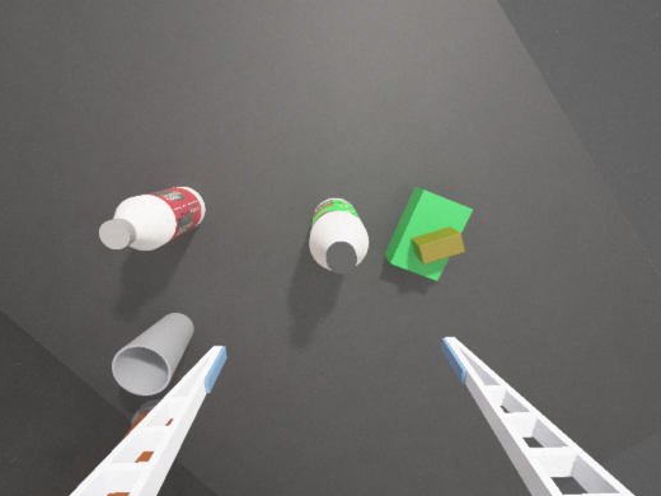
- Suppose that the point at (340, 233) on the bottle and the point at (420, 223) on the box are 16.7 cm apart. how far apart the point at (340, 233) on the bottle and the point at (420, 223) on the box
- I get 16.7 cm.
